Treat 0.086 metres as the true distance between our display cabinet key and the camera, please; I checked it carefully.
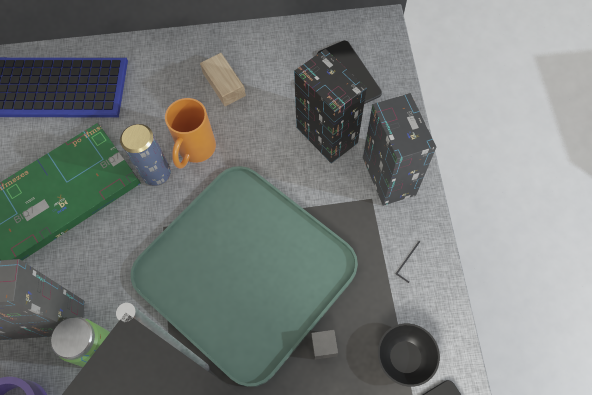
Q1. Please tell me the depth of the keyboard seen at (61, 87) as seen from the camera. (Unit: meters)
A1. 1.094 metres.

